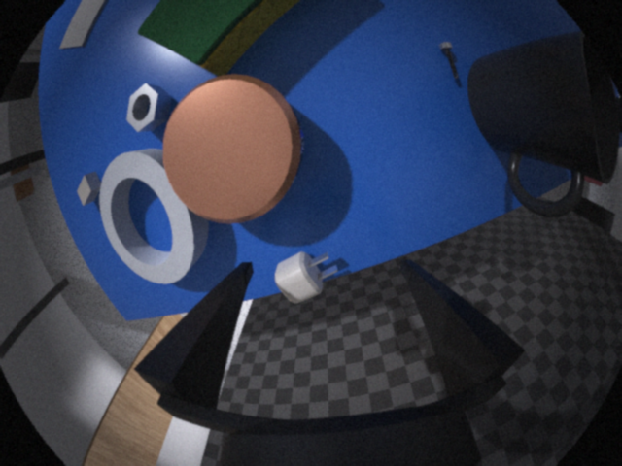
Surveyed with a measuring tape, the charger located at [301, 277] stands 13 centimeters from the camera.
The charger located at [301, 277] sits 13 centimeters from the camera.
